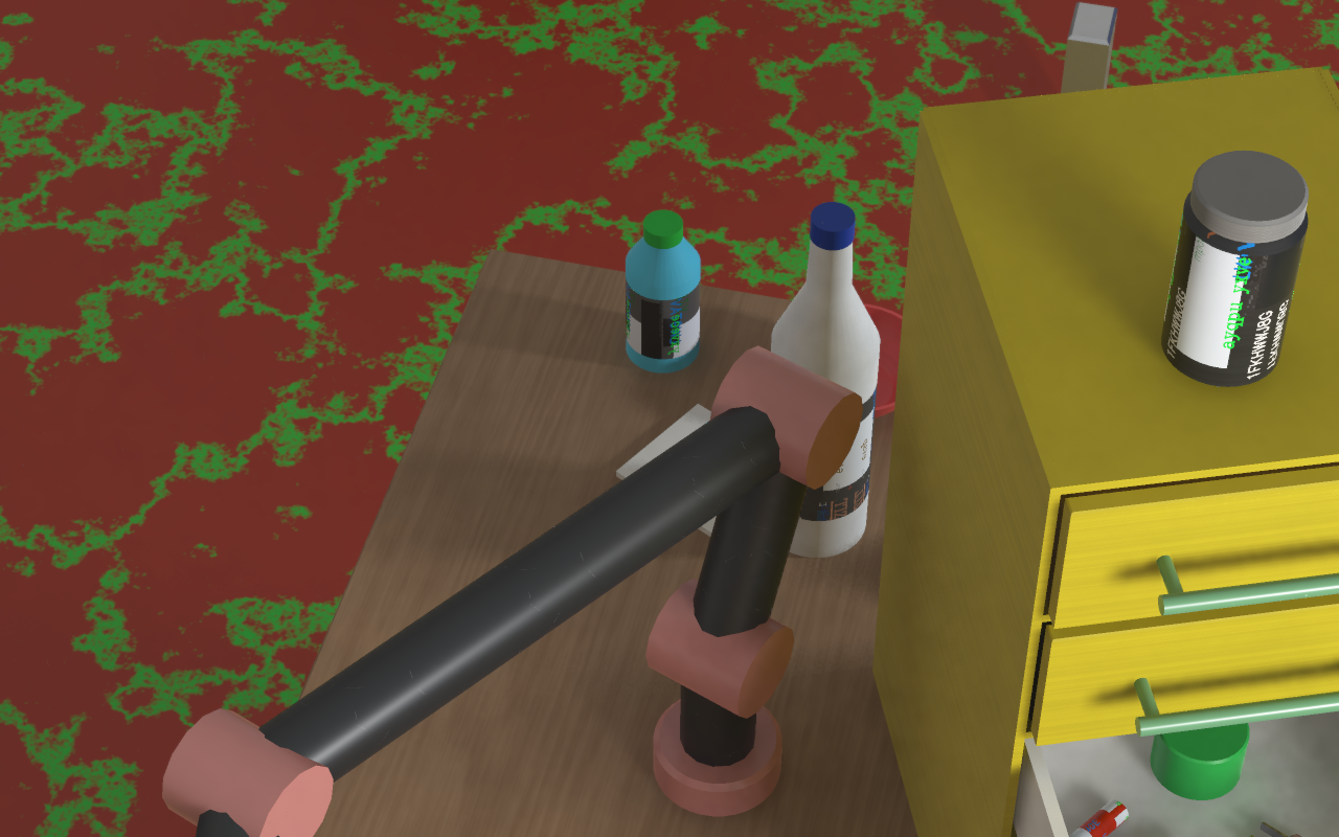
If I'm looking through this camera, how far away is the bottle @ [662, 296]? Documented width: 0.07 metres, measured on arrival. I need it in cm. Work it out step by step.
Real span = 7.0 cm, as given
Edges: (626, 291), (699, 291)
Span in the image = 699 - 626 = 73 px
Focal length ≈ 2960 px
Distance from the camera = focal length * real span / span in the image = 2960 * 7.0 / 73 = 283.8 cm
